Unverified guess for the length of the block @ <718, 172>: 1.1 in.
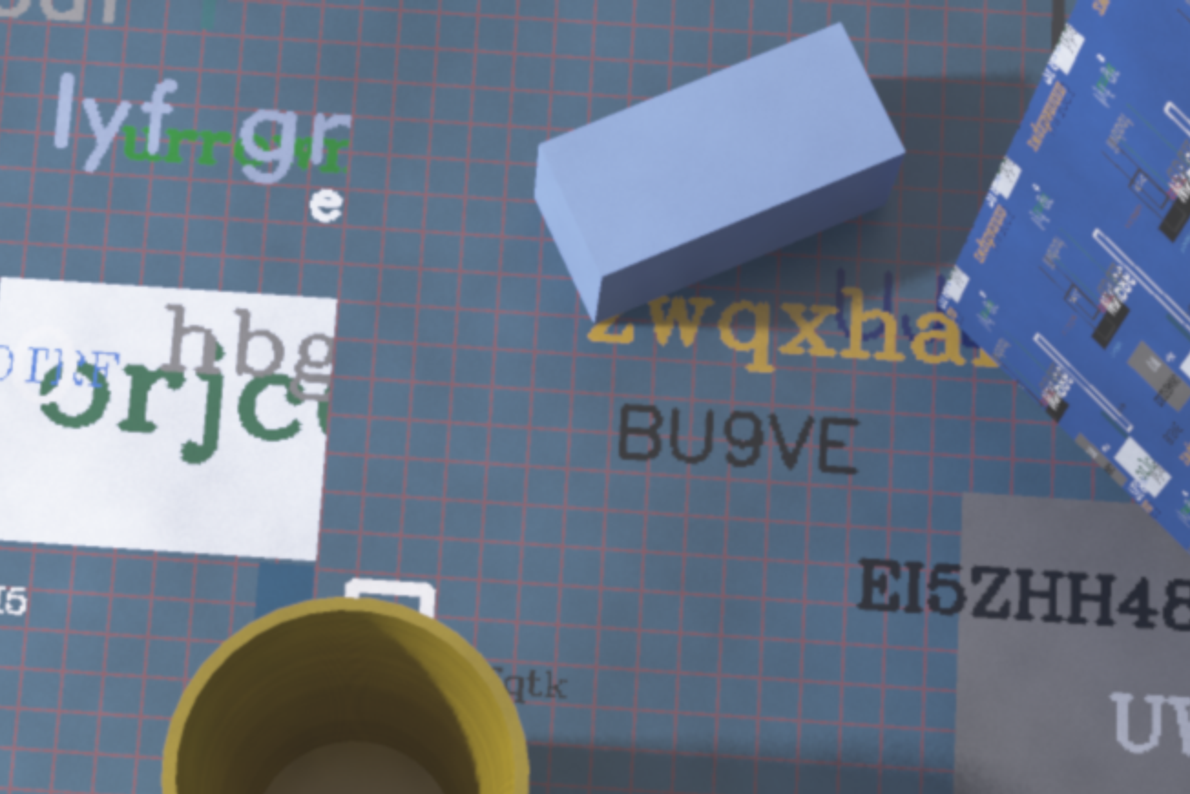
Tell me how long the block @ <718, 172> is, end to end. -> Around 3.4 in
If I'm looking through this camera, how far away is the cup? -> Around 30 in
